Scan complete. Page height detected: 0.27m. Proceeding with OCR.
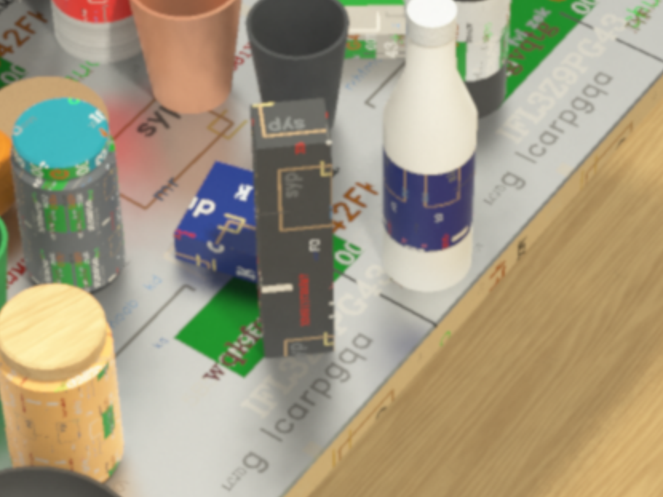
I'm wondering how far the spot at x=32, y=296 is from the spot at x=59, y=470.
They're about 0.11m apart.
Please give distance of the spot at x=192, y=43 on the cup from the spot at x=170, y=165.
Roughly 0.09m in a straight line.
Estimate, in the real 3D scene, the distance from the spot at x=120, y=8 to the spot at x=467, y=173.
~0.32m
